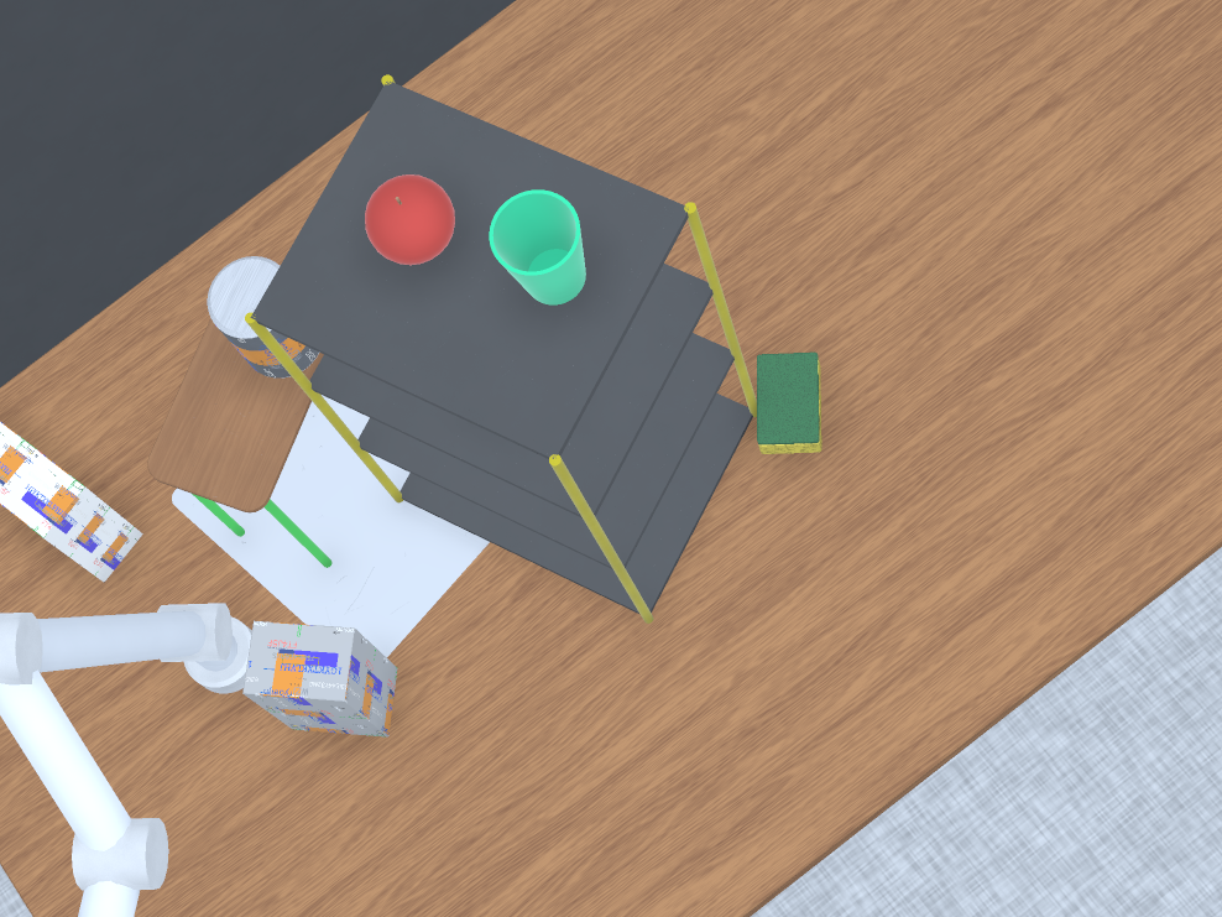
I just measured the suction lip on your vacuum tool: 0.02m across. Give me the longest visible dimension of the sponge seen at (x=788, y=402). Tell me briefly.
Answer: About 0.09m.
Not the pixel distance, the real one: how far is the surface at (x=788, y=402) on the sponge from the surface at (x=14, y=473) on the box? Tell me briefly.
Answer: Roughly 0.72m in a straight line.
